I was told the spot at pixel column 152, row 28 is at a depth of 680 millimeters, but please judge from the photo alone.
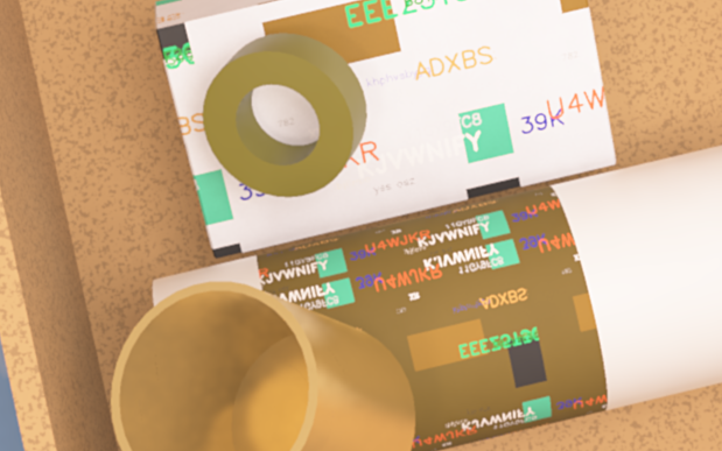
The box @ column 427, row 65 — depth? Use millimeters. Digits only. 785
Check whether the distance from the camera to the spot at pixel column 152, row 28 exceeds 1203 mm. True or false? False.
